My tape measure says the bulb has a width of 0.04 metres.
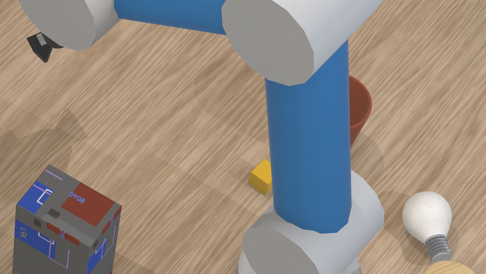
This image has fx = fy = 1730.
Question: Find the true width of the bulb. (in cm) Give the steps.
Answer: Real size = 4.0 cm (from the question)
Answer: 4.0 cm
